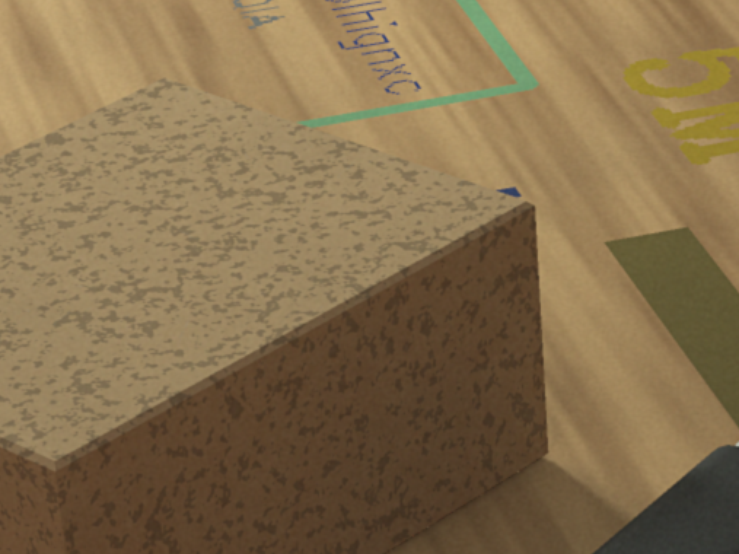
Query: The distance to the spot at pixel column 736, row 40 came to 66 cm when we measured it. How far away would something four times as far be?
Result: It works out to 264 cm.
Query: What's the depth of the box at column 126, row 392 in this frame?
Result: The depth is 48.2 cm.
